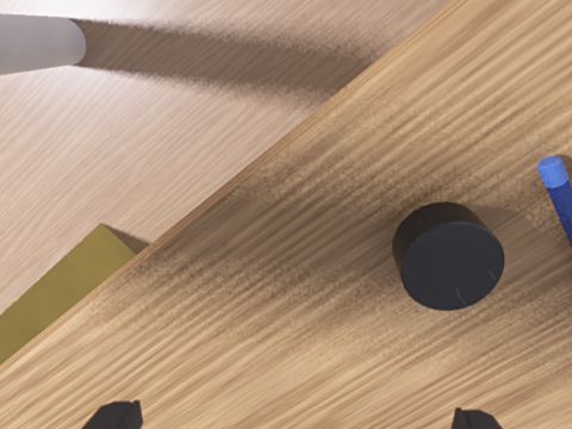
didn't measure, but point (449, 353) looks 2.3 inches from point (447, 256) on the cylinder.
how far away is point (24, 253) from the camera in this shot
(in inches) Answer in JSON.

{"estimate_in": 42.4}

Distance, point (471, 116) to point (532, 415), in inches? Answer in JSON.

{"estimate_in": 6.3}

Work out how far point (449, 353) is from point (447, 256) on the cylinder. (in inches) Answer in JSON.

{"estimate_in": 2.7}

